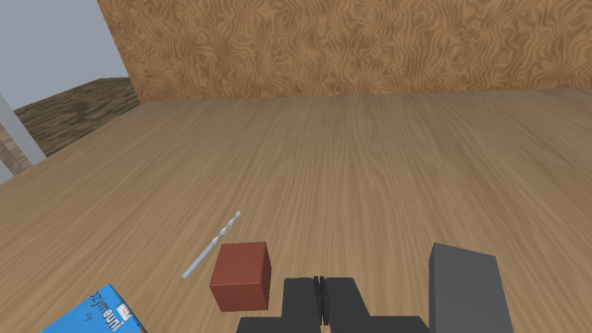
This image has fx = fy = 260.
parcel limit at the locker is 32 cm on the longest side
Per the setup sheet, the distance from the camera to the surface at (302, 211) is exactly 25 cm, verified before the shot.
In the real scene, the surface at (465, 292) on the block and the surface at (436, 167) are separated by 16 cm, point to point.
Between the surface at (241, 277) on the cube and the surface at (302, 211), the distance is 10 cm.
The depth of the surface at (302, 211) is 25 cm.
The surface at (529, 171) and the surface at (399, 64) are 28 cm apart.
